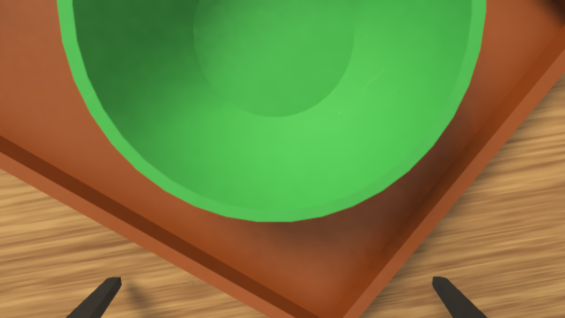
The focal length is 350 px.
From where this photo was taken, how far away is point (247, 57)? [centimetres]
10.1 centimeters
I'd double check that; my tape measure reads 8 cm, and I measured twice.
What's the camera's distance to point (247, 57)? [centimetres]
8 centimeters
